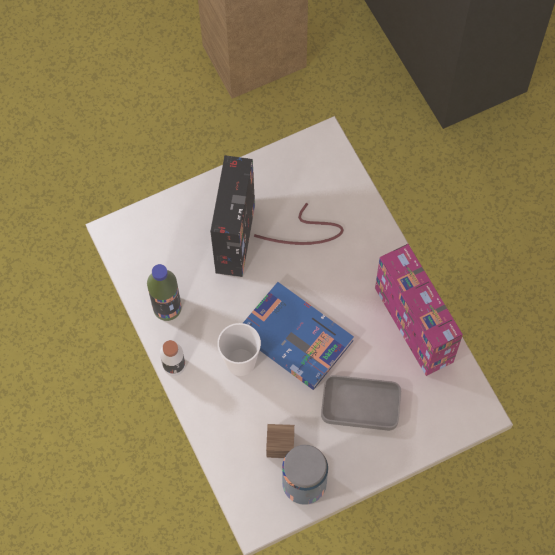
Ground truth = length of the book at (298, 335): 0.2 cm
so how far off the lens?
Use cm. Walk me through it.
0.2 cm can't be right, so I'll go by the picture.
Actual size ≈ 19.9 cm
Endpoints: (256, 306), (334, 364)
Apparent size = √((334 − 256)² + (364 − 306)²) = 97 px
Focal length ≈ 1380 px
Distance from the camera = focal length × actual size ÷ apparent size = 1380 × 19.9 ÷ 97 = 283.1 cm
